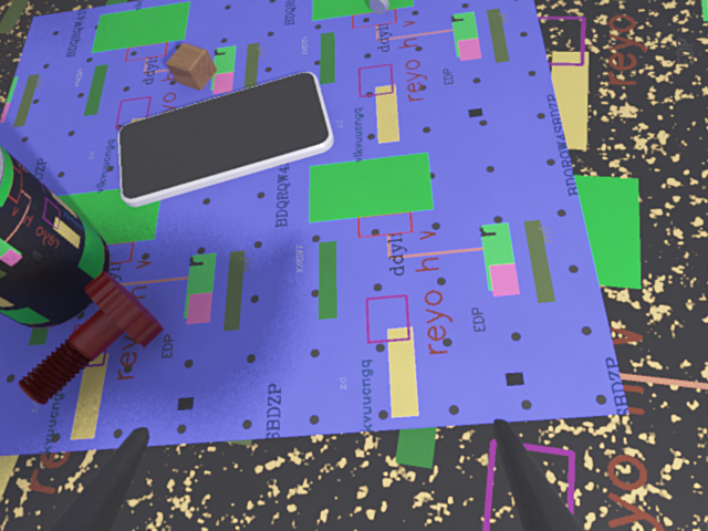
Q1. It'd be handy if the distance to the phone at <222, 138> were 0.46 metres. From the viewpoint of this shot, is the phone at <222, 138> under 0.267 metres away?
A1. No.

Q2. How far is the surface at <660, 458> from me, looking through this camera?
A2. 0.292 metres.

